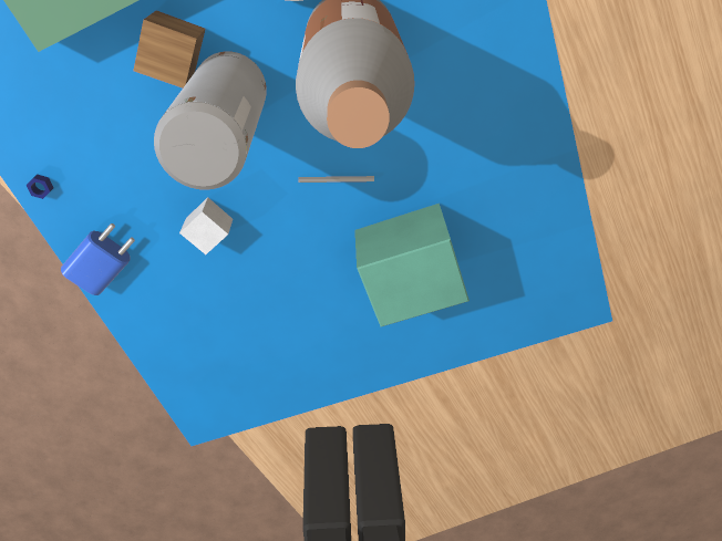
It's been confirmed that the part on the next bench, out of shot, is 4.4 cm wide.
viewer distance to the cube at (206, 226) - 51.5 cm
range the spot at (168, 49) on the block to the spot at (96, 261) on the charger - 19.4 cm
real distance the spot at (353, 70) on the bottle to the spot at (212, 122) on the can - 8.9 cm
